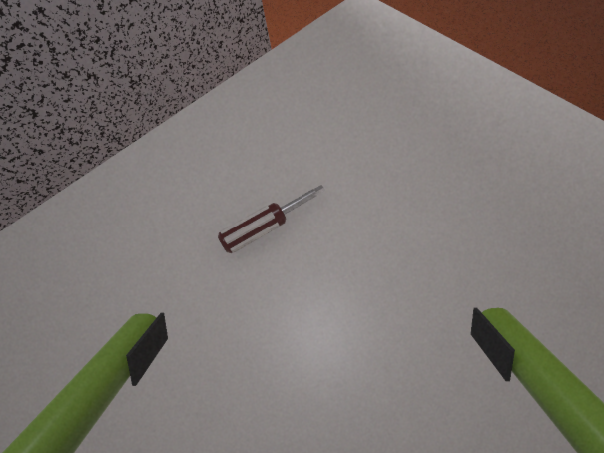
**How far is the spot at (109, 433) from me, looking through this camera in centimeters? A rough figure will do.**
It's 29 centimetres away.

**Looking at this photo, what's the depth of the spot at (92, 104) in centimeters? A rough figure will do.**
The depth is 67 centimetres.

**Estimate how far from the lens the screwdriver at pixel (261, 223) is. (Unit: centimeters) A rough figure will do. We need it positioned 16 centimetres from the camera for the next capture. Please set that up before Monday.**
I'd estimate 34 centimetres.

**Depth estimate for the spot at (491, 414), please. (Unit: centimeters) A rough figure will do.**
Roughly 27 centimetres from the viewpoint.

